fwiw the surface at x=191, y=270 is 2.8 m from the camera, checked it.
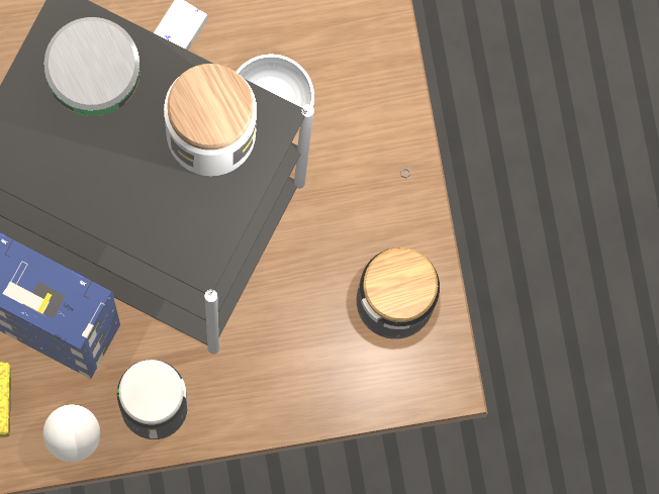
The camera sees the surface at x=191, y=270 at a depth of 2.8 m.
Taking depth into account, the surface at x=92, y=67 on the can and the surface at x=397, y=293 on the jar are 0.42 m apart.
